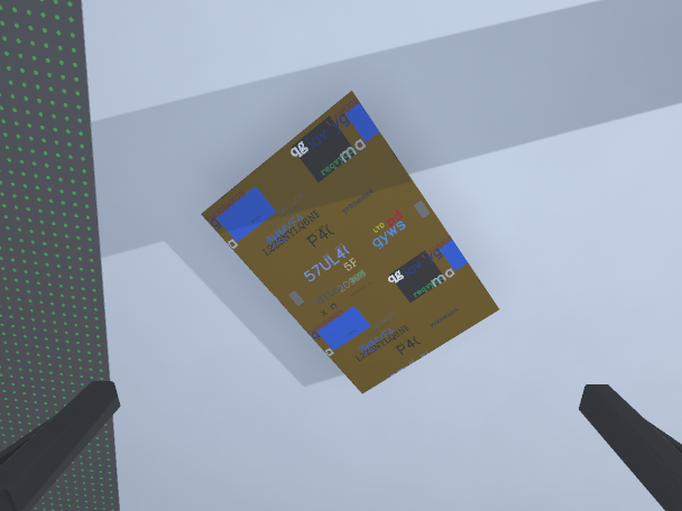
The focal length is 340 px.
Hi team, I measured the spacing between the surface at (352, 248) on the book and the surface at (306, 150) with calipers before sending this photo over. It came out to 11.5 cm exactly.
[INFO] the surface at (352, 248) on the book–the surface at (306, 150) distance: 11.5 cm.
